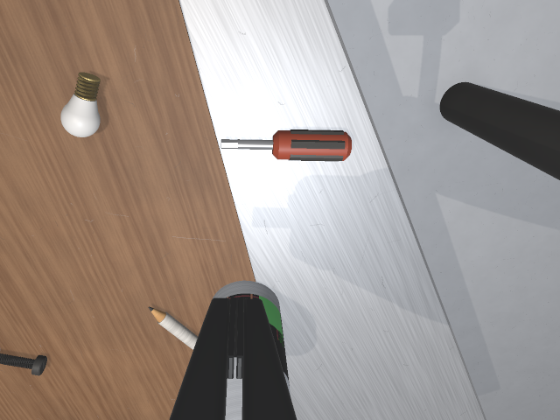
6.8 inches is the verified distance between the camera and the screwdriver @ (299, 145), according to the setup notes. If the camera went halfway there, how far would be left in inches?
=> 3.4 inches.
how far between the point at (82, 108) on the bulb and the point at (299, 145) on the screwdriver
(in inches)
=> 3.6 inches.
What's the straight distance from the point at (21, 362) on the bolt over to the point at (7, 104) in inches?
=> 6.1 inches.
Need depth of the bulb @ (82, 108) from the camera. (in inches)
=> 6.1 inches.
